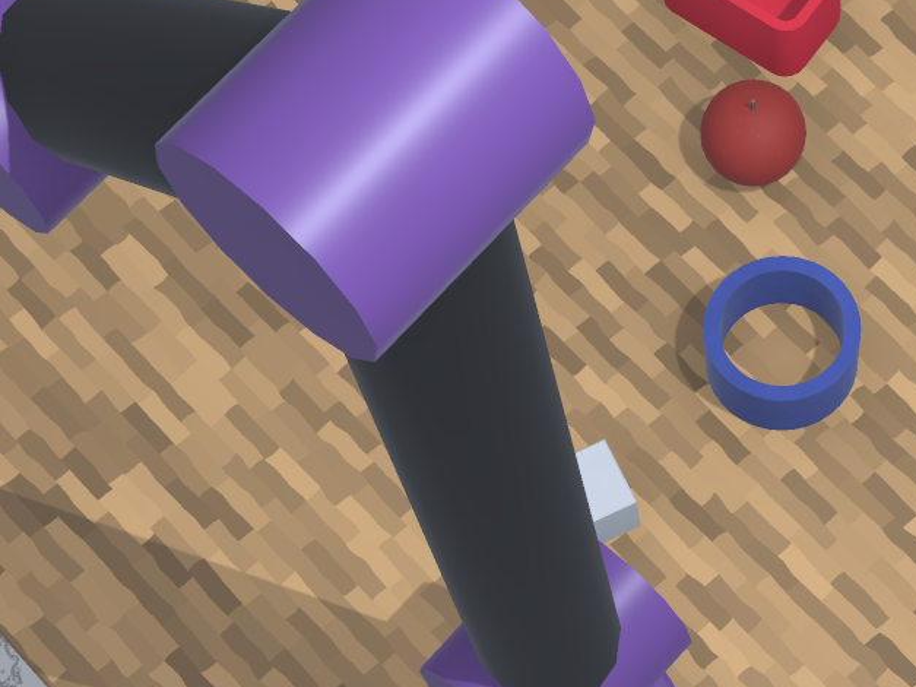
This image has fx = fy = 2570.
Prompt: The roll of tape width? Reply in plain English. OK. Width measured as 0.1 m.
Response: That's given as 0.1 m.

